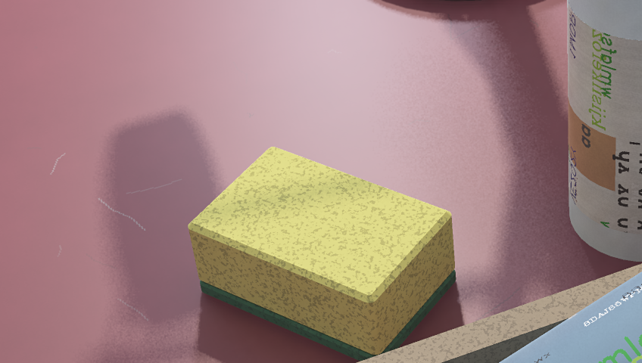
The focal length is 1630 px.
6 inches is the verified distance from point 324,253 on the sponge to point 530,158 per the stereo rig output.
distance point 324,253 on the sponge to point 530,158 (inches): 6
